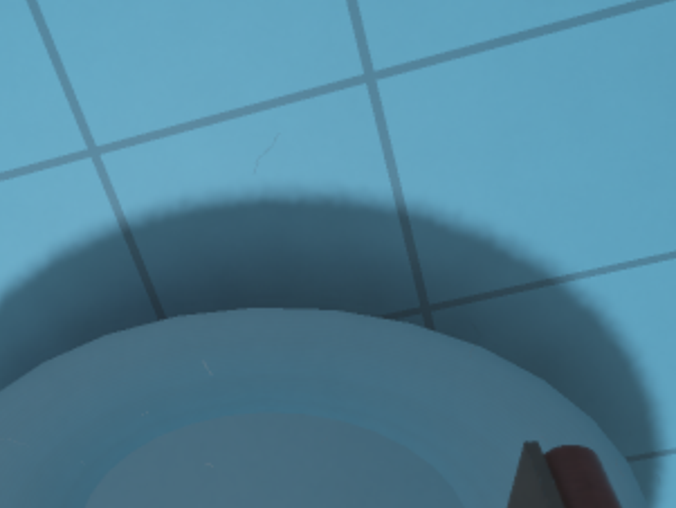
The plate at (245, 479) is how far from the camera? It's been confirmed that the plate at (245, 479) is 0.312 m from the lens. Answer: It's 0.312 m.
